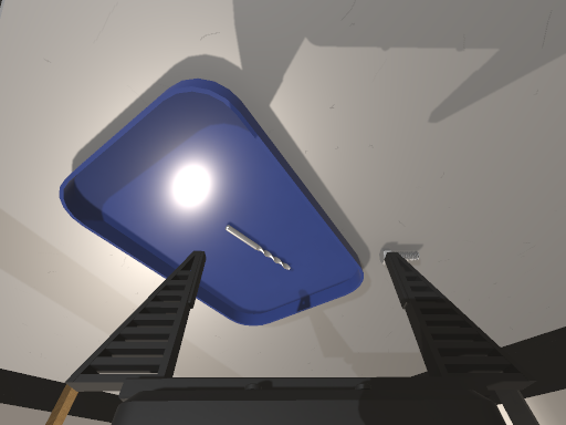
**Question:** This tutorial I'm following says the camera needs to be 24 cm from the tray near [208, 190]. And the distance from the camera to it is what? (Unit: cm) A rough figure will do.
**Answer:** 20 cm

